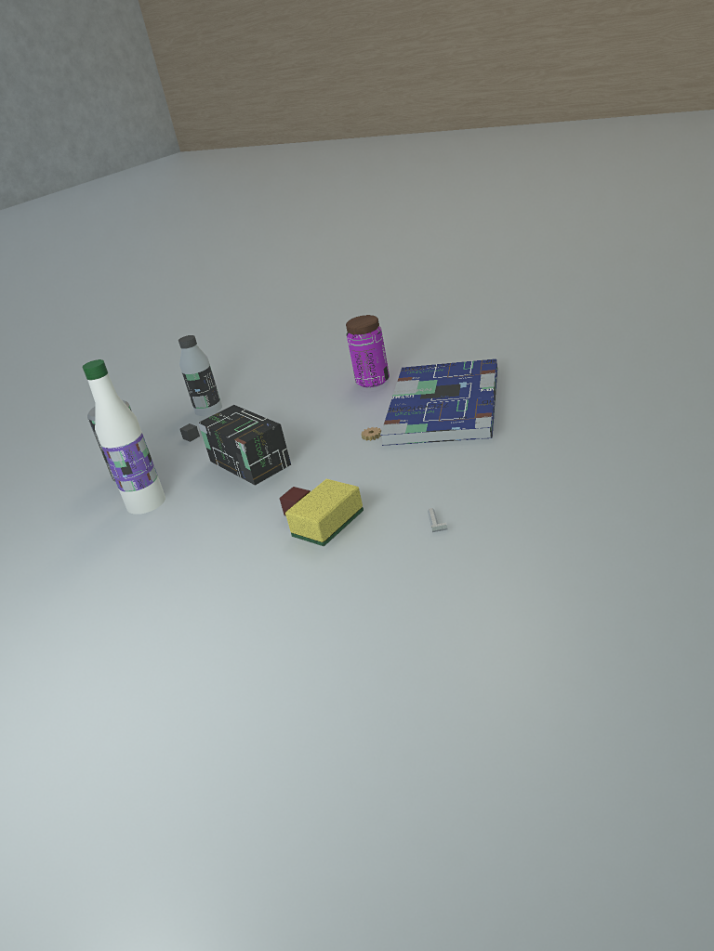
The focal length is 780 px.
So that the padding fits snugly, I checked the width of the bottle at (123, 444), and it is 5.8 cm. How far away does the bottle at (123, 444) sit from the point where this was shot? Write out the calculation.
Actual size = 5.8 cm (as stated)
Edge pixels: (100, 444), (139, 428)
Size in pixels = √((139 − 100)² + (444 − 428)²) = 42 px
Distance = focal length × actual size ÷ size in pixels = 780 × 5.8 ÷ 42 = 107.7 cm
